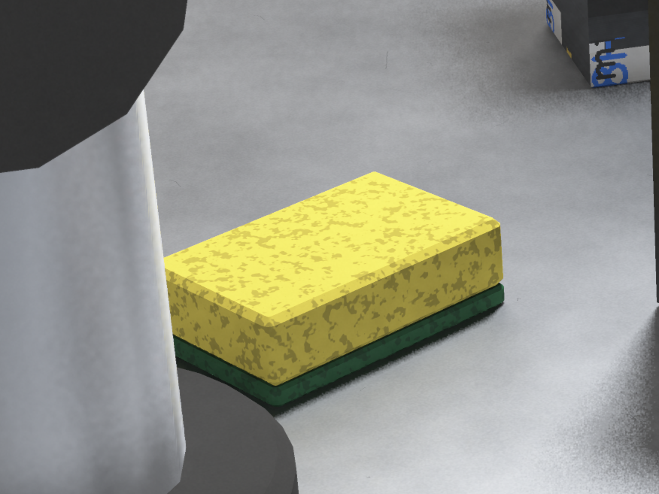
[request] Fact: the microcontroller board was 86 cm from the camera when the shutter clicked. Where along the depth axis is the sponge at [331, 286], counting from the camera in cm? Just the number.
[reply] 70.2
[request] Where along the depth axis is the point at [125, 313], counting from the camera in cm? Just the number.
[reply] 56.4
